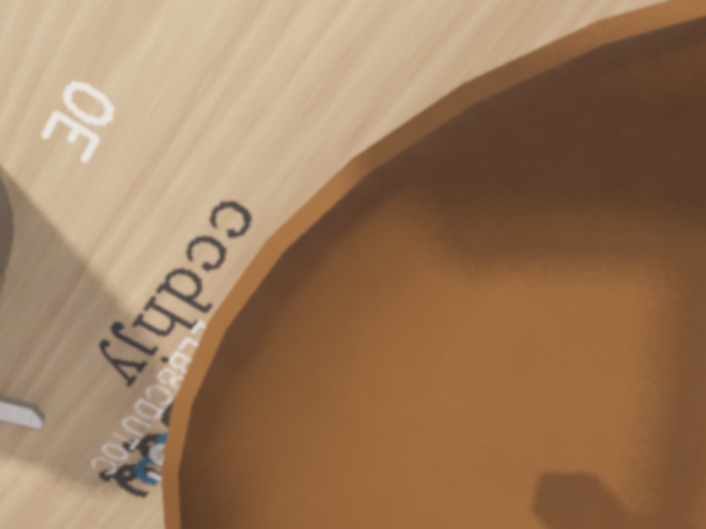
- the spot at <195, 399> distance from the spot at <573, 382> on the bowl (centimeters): 9
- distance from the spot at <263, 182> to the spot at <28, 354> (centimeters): 7
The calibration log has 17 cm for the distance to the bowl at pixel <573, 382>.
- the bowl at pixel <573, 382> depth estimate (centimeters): 17
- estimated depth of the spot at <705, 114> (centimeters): 13
